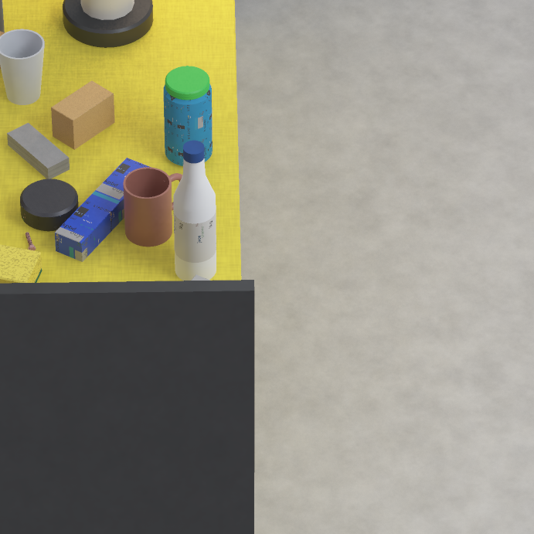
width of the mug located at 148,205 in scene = 0.07m
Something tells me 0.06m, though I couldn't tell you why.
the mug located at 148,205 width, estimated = 0.07m
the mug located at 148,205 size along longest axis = 0.11m
